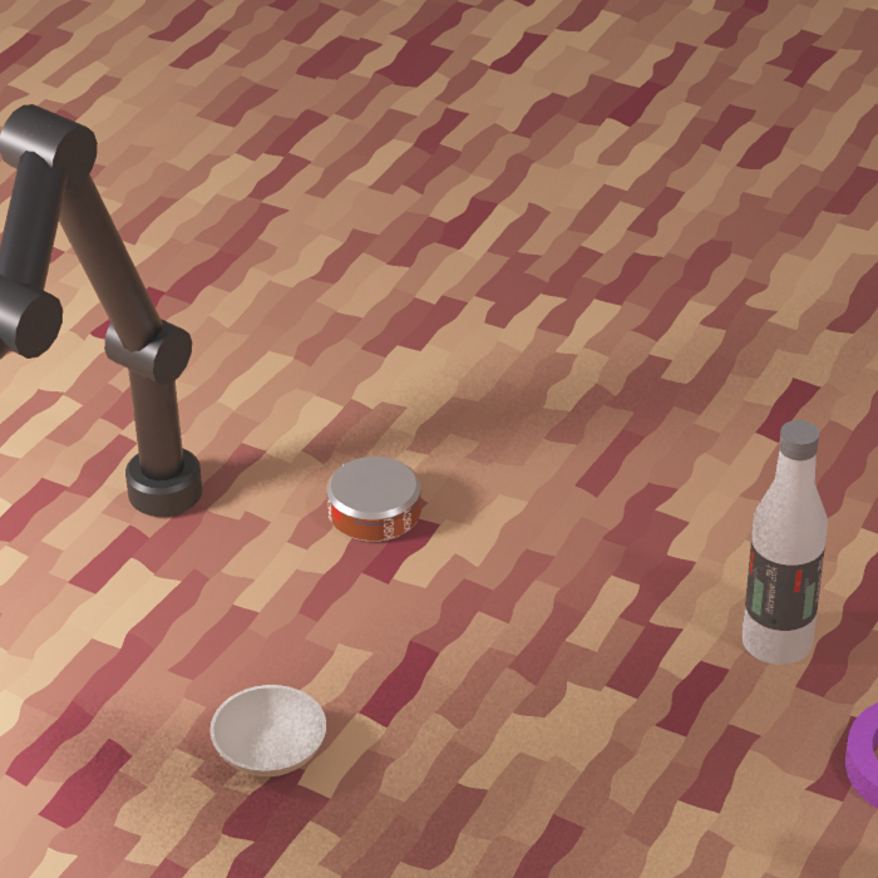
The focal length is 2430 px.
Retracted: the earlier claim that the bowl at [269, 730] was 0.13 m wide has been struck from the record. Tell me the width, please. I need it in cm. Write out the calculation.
Depth ~ 199.2 cm
Edge pixels: (210, 730), (325, 730)
Span in pixels = 325 - 210 = 115 px
Real span = depth * span in pixels / focal length = 199.2 * 115 / 2430 = 9.4 cm
